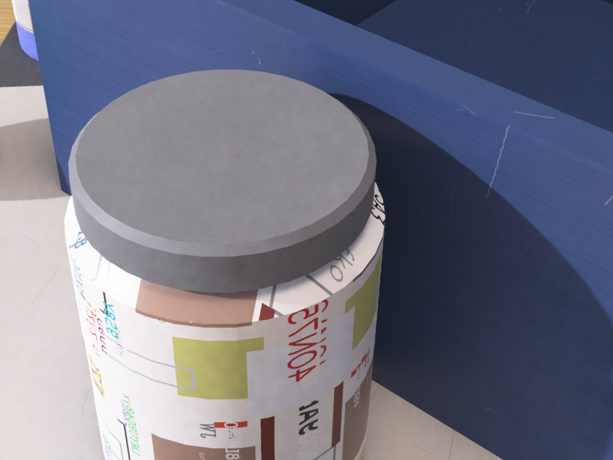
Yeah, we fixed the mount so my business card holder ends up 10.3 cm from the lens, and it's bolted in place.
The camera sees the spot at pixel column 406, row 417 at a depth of 34.2 cm.
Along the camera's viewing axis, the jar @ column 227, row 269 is 23.5 cm out.
